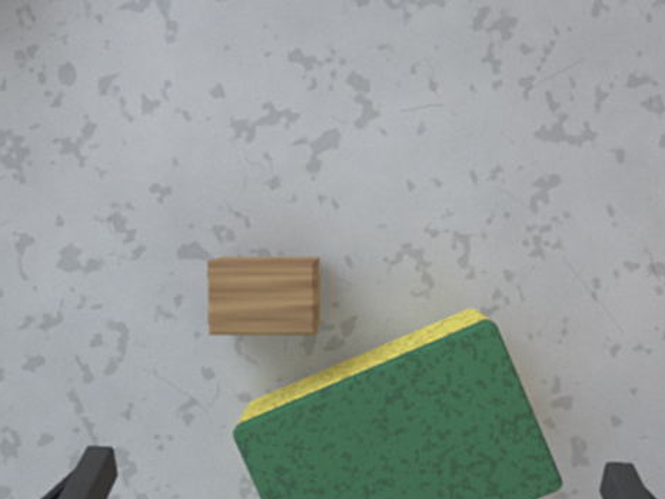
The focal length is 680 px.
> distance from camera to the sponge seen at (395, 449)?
Approx. 0.211 meters.
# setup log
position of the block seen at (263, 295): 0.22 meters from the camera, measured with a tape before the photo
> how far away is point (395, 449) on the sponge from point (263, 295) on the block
Approx. 0.064 meters.
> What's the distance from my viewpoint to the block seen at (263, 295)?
0.22 meters.
